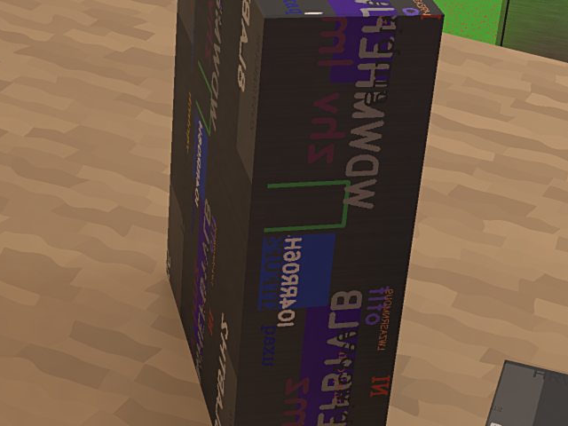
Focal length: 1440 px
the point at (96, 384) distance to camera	0.63 metres
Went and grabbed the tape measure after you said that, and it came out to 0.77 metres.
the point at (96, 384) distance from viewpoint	0.77 metres
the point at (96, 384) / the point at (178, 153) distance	0.14 metres
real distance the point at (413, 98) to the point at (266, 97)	0.07 metres
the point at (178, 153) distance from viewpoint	0.8 metres
